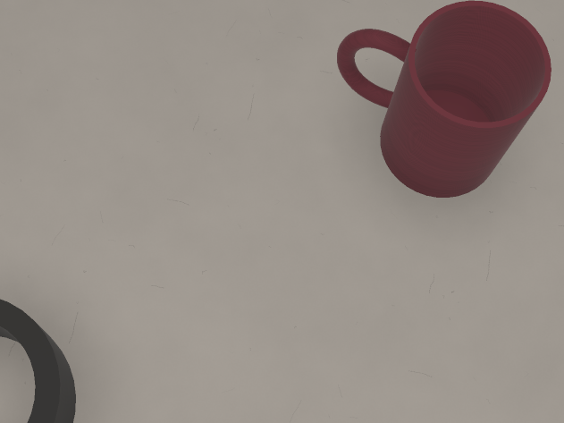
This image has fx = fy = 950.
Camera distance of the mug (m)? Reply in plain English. The depth is 0.553 m.
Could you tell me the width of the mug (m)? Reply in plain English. My estimate is 0.101 m.
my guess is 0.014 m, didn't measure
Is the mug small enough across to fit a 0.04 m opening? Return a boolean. false
